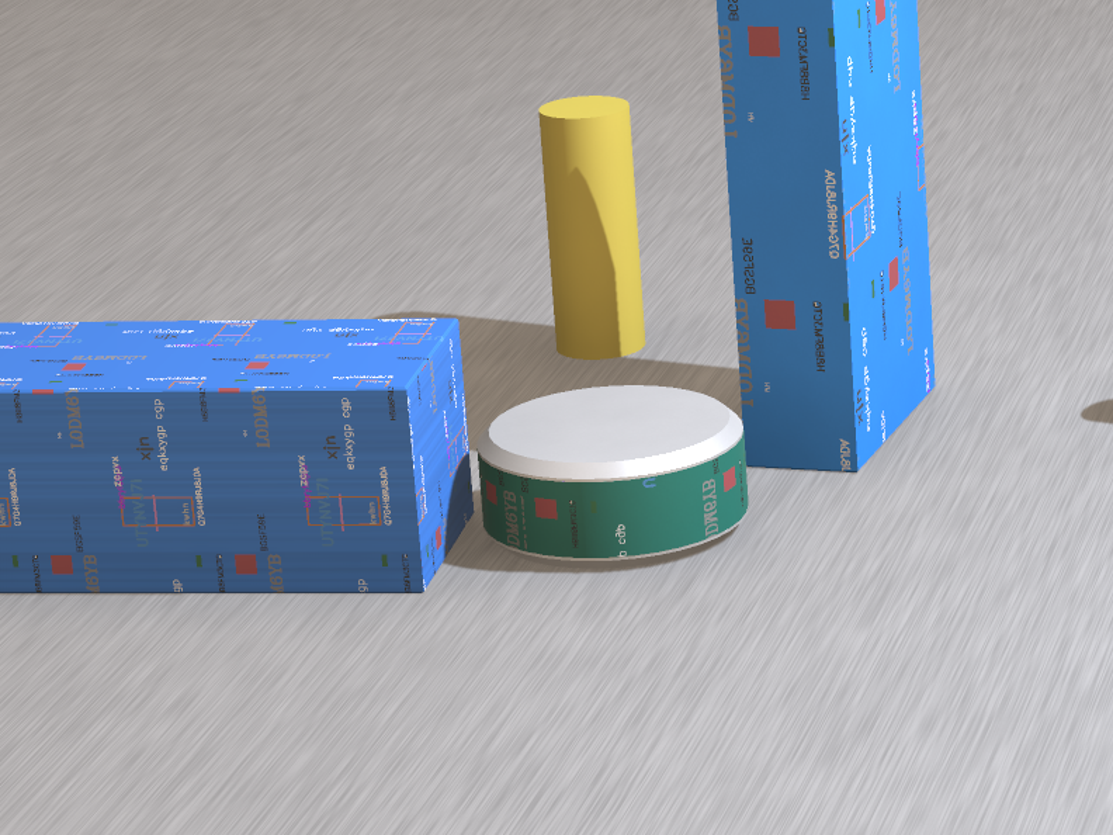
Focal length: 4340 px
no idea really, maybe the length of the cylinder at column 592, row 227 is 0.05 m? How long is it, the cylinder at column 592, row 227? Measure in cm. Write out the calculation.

Depth ≈ 155.7 cm
Opposite edges: (583, 96), (601, 359)
Size in pixels = √((601 − 583)² + (359 − 96)²) = 264 px
True size = depth × size in pixels ÷ focal length = 155.7 × 264 ÷ 4340 = 9.5 cm
